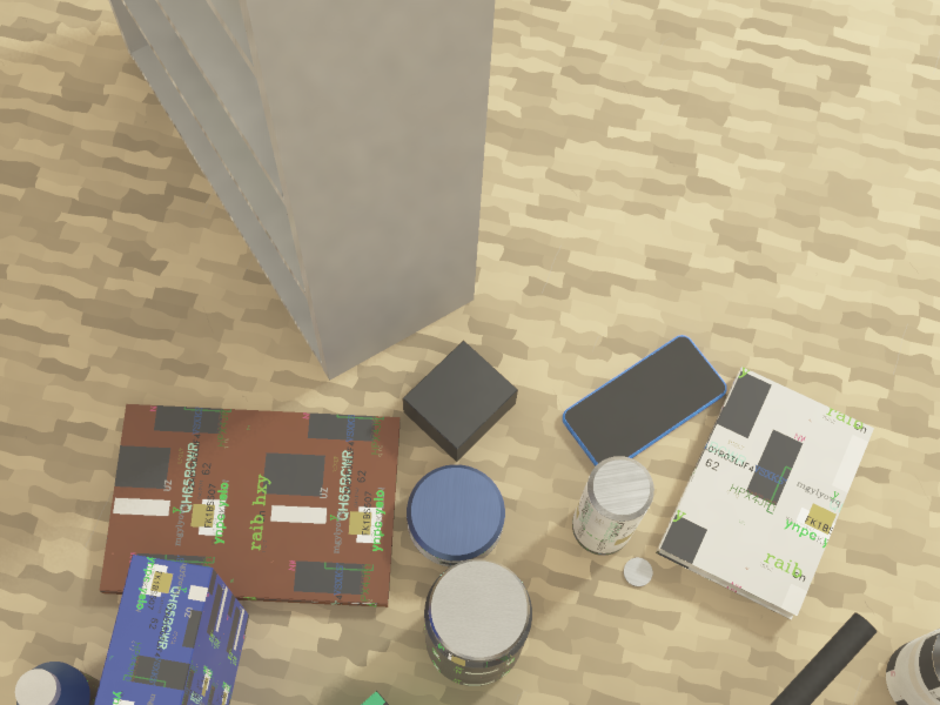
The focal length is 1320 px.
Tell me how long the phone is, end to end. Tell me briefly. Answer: Approximately 14.6cm.
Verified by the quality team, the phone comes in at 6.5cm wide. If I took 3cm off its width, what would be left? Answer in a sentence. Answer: That comes to 3.5cm.
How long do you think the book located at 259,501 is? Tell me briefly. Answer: 22.9cm.
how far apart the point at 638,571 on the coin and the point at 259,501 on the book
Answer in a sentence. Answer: I get 31.4cm.
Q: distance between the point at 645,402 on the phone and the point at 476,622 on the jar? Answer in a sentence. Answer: I get 28.1cm.
